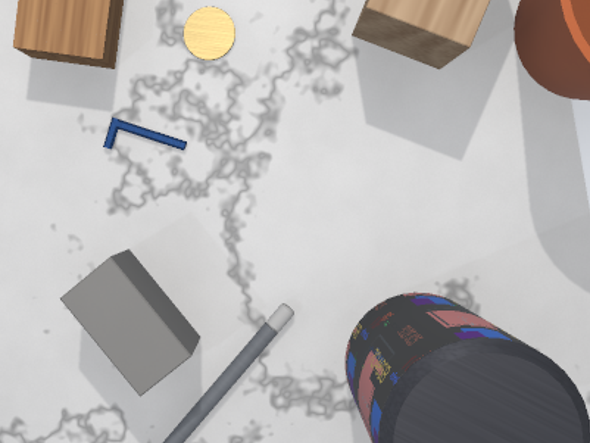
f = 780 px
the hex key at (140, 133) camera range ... 36 cm
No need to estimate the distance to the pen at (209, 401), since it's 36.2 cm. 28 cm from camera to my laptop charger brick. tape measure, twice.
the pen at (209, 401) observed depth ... 36.2 cm
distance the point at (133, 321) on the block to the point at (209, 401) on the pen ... 6.5 cm
